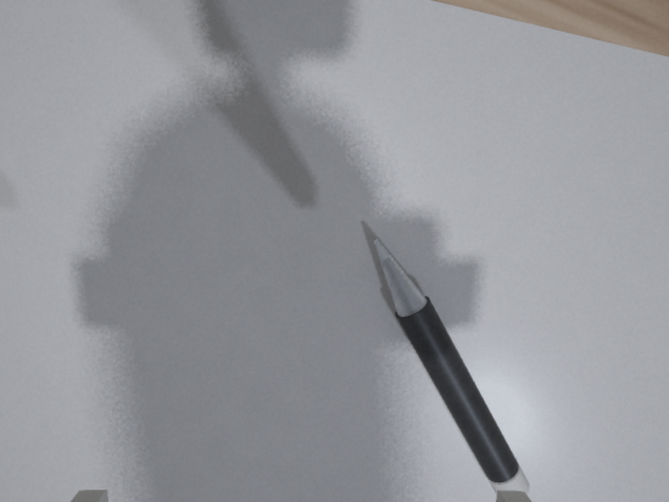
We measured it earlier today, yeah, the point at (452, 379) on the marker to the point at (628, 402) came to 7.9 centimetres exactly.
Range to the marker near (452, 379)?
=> 17.6 centimetres
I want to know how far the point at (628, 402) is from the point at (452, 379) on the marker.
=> 7.9 centimetres
